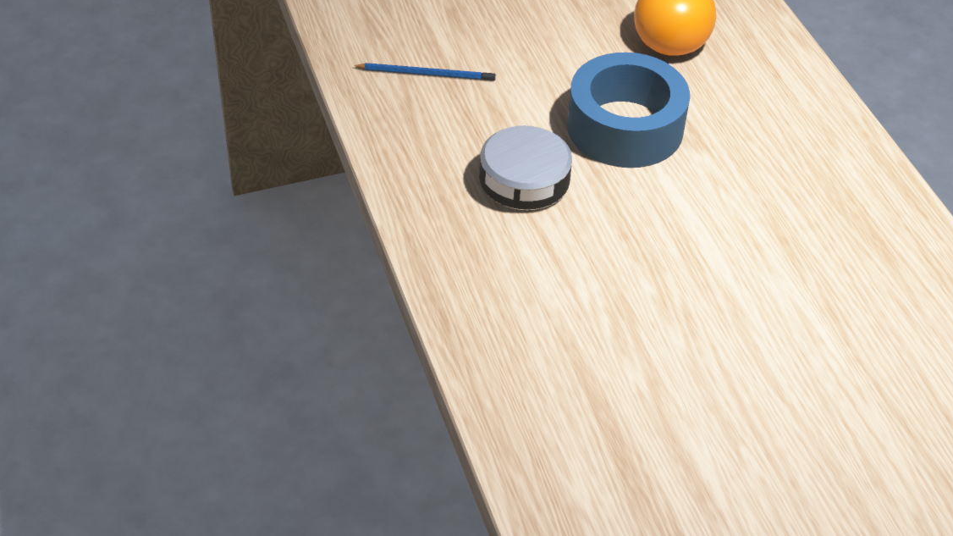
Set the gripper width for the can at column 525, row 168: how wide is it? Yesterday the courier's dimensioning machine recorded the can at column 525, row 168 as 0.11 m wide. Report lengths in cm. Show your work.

Physical size = 11.0 cm (from the question)
So the width is 11.0 cm.
